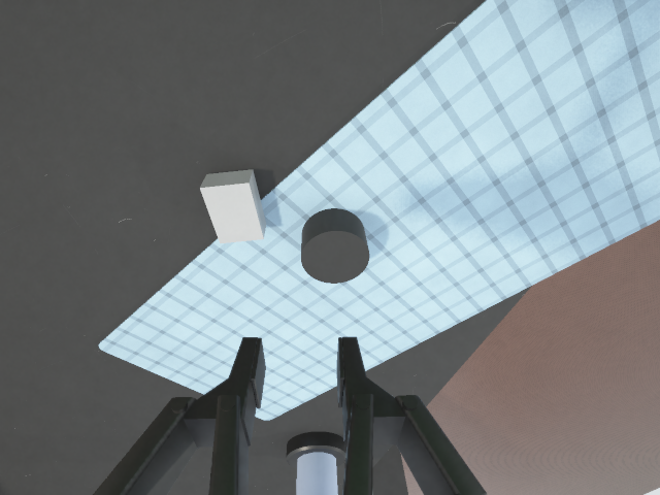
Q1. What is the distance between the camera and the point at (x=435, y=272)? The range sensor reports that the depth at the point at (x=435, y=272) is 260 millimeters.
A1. 260 millimeters

